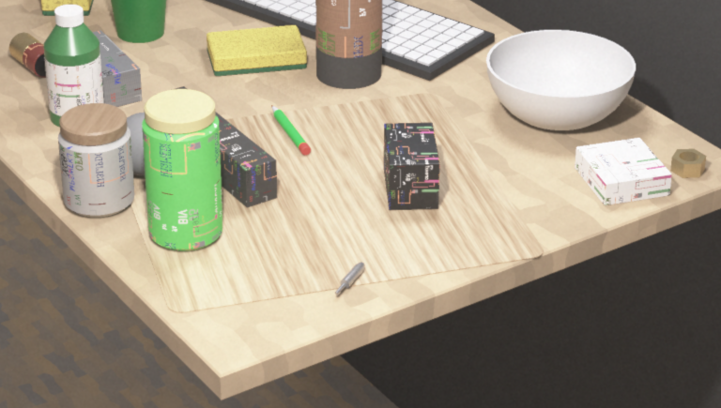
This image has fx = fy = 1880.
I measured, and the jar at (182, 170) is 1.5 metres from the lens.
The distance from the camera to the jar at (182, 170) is 1.5 metres.
